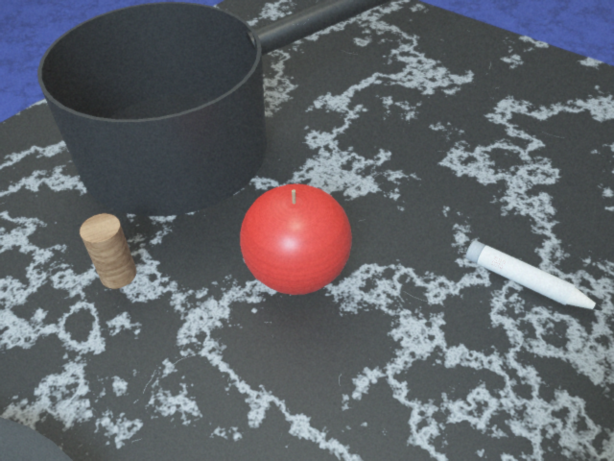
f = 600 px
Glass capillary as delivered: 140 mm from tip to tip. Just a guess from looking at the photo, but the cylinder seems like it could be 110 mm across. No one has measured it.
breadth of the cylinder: 25 mm.
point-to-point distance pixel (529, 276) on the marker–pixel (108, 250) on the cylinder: 287 mm.
